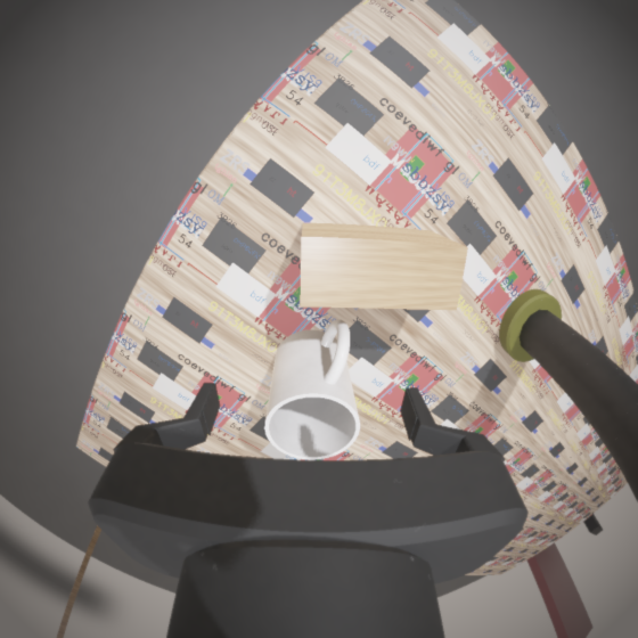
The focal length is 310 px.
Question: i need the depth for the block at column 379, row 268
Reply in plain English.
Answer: Around 207 millimetres.

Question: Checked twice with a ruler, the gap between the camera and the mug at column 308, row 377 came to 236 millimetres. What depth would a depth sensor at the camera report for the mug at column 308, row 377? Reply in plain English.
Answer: 236 millimetres.

